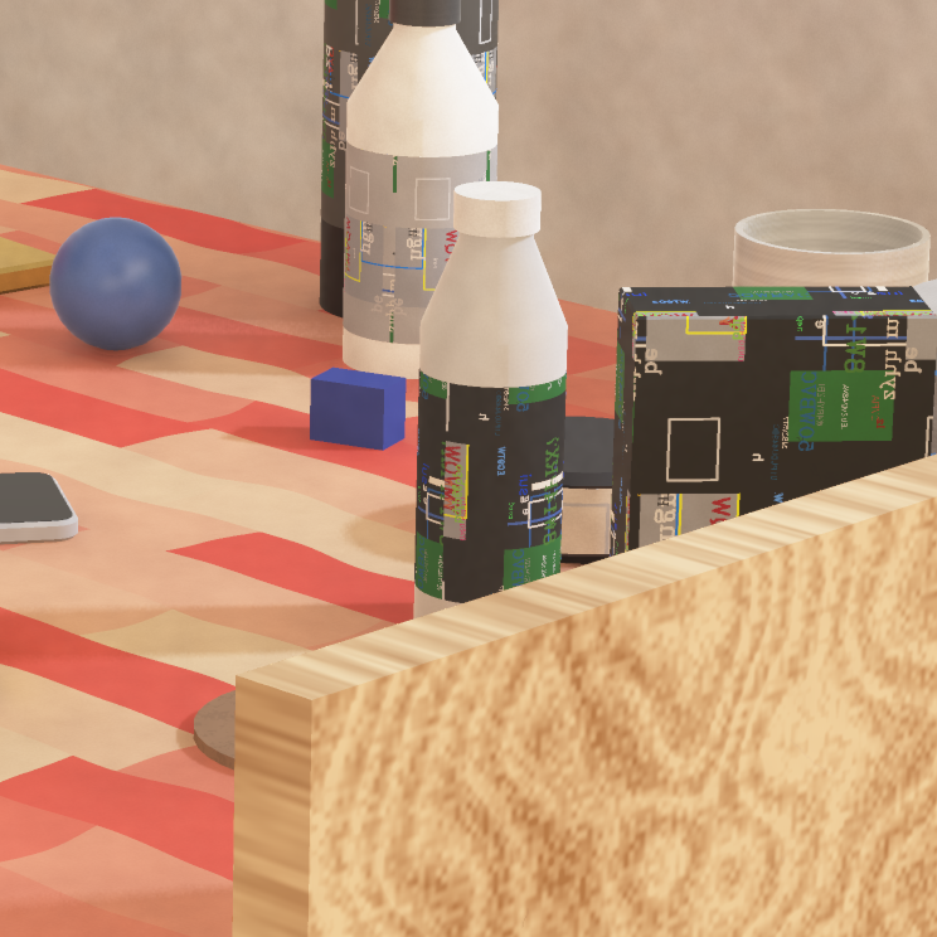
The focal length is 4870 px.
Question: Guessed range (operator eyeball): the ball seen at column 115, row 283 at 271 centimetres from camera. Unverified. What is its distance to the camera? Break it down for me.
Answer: Actual span: about 5.5 cm
Endpoints: (49, 283), (180, 283)
Apparent span = 180 - 49 = 131 px
Depth = focal length * actual span / apparent span = 4870 * 5.5 / 131 = 204.5 cm
